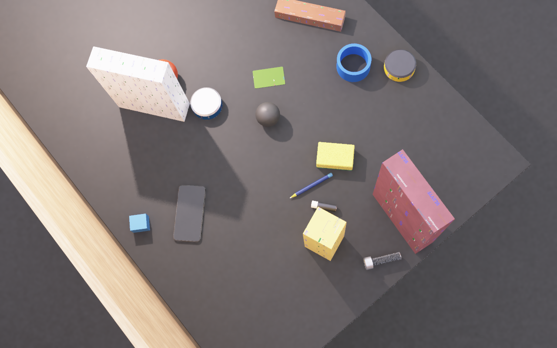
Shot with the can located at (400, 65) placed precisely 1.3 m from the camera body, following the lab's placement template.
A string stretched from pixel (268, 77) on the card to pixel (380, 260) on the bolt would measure 0.42 m.
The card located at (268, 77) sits 1.34 m from the camera.
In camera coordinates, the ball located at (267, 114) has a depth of 1.27 m.
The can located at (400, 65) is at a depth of 1.3 m.
